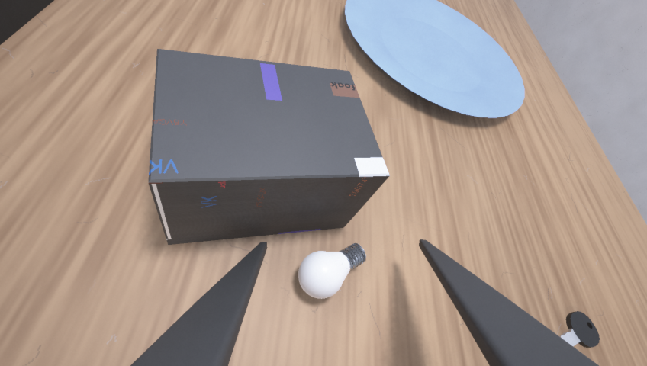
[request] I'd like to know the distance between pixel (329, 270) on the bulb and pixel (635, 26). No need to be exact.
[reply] 66 cm
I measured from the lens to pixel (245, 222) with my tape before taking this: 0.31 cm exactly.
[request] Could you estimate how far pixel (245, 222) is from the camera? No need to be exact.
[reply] That 0.31 cm doesn't fit this picture. I'd estimate 15 cm.
